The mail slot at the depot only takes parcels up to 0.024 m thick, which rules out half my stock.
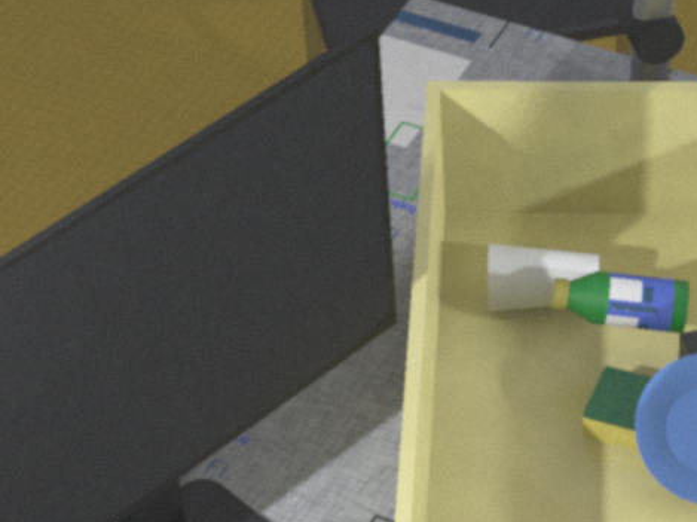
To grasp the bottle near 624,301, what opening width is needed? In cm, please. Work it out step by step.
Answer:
Distance from the camera ≈ 251.6 cm
Opposite edges: (617, 326), (623, 274)
Size in pixels = sqrt((623 - 617)^2 + (326 - 274)^2) = 52 px
Focal length ≈ 2630 px
Actual size = distance from the camera * size in pixels / focal length = 251.6 * 52 / 2630 = 5.0 cm
